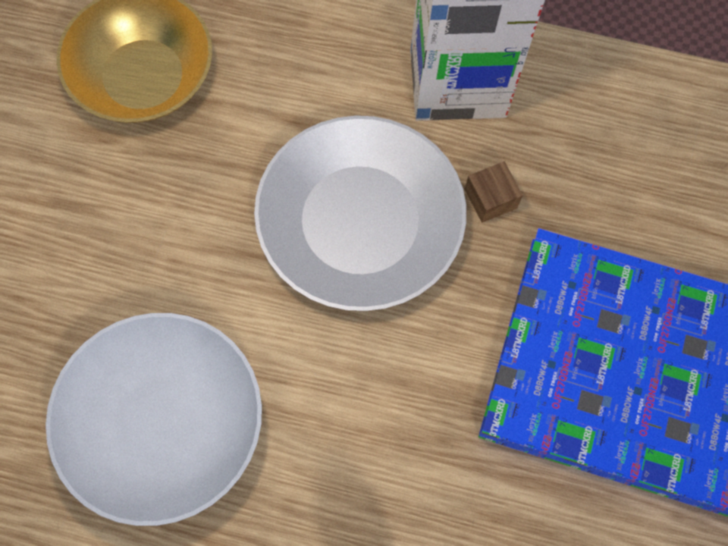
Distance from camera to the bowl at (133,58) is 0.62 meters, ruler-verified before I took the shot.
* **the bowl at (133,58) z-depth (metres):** 0.62
